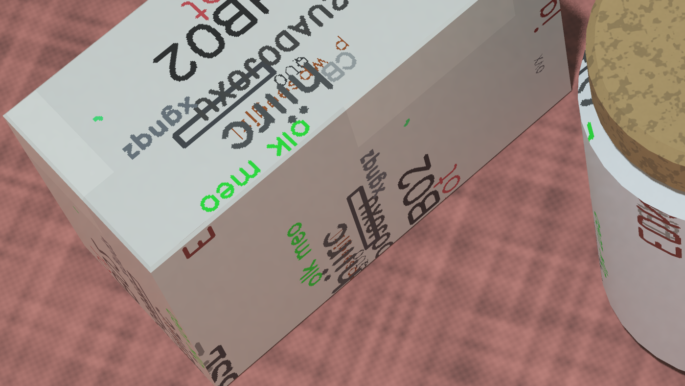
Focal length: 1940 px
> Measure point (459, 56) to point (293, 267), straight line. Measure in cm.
Approx. 6.7 centimeters.
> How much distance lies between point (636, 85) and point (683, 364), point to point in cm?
Approx. 9.9 centimeters.
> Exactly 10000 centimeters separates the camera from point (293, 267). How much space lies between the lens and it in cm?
10000 centimeters can't be right. It looks like about 48.6 centimeters.
